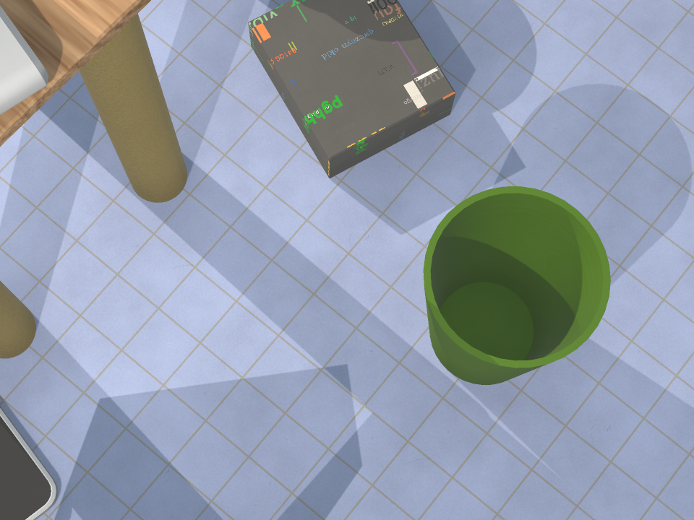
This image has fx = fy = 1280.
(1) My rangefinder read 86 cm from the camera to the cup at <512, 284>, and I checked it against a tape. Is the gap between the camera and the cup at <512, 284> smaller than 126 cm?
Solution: Yes.
